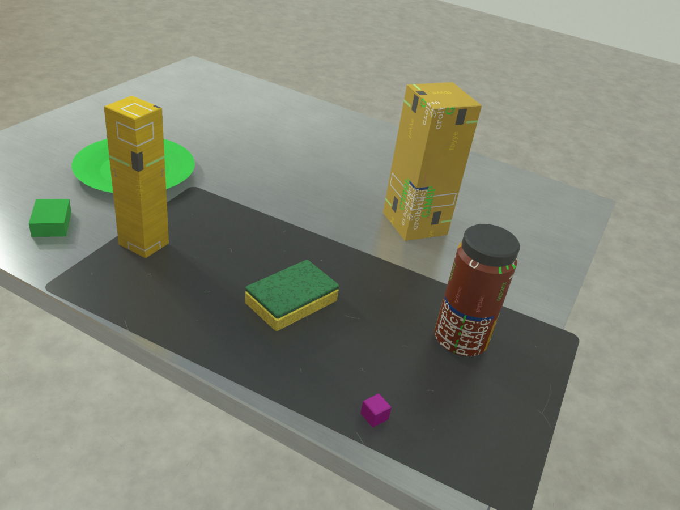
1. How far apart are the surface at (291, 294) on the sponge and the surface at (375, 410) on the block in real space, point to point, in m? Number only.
0.173
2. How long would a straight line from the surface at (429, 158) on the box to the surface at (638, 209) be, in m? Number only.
2.275
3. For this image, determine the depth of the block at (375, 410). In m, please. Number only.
0.605
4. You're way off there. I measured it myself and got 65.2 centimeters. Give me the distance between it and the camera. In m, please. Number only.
0.652
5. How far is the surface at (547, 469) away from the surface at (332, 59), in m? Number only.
2.967
